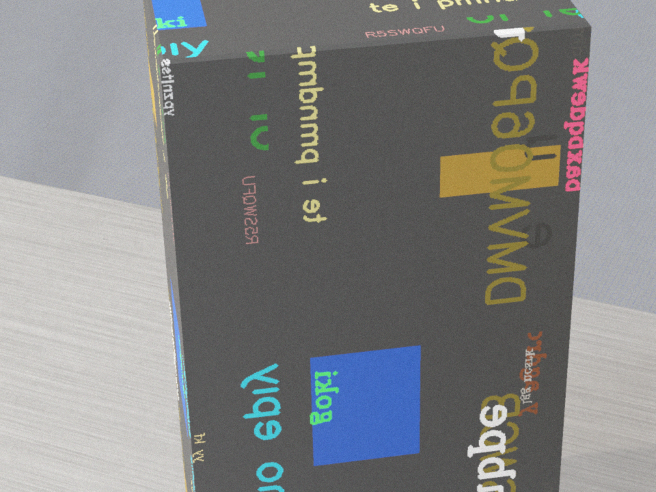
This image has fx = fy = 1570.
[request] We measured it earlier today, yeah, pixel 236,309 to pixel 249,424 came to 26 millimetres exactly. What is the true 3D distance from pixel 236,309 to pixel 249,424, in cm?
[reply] 2.6 cm
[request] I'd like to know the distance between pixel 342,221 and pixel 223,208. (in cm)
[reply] ~2.1 cm
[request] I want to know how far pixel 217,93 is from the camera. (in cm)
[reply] ~26 cm
